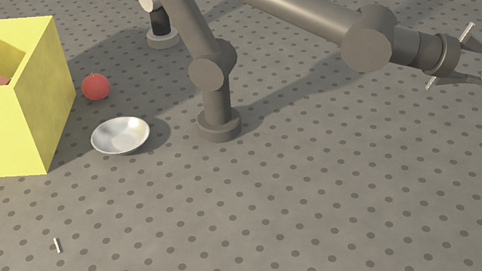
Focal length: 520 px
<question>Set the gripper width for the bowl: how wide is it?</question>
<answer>12.8 cm</answer>
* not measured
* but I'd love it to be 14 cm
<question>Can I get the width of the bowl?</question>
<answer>12.8 cm</answer>
